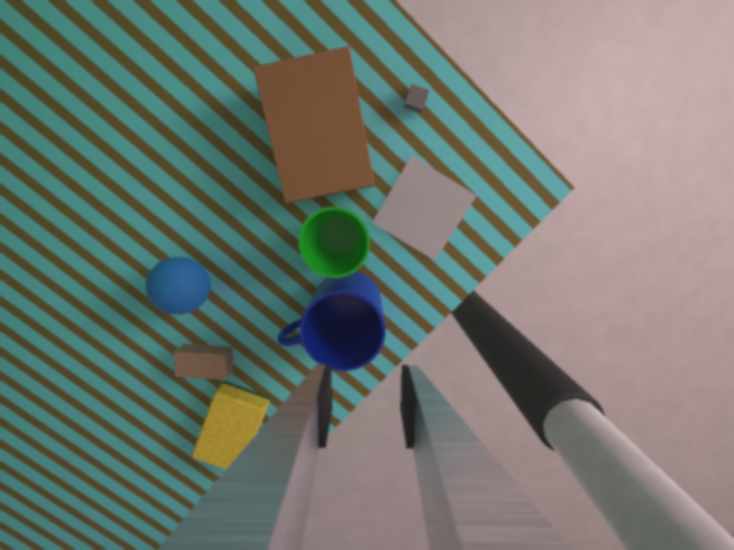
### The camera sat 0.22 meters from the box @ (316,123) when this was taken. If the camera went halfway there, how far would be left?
0.11 meters

